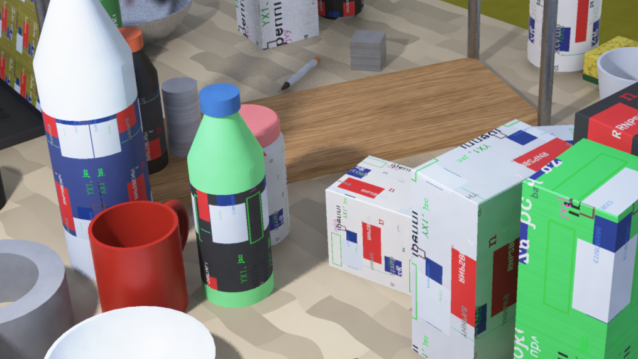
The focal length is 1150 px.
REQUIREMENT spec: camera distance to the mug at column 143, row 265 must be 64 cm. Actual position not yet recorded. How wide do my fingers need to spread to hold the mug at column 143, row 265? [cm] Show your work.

Distance from the camera ≈ 88.0 cm
Edge pixels: (92, 256), (182, 256)
Span in pixels = 182 - 92 = 90 px
True span = distance from the camera · span in pixels / focal length = 88.0 · 90 / 1150 = 6.9 cm
